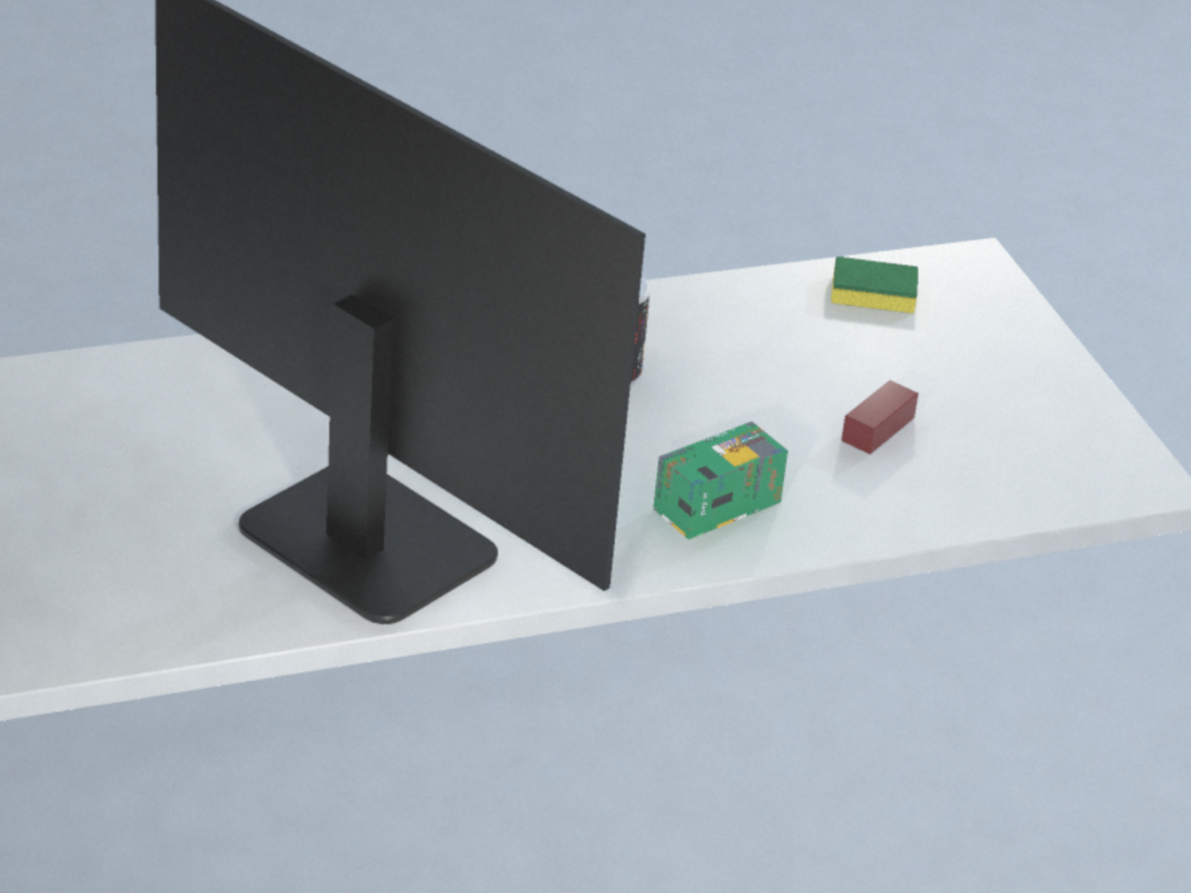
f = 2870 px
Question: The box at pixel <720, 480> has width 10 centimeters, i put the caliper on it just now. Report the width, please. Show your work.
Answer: Physical size = 10.0 cm (your figure)
Answer: 10.0 cm
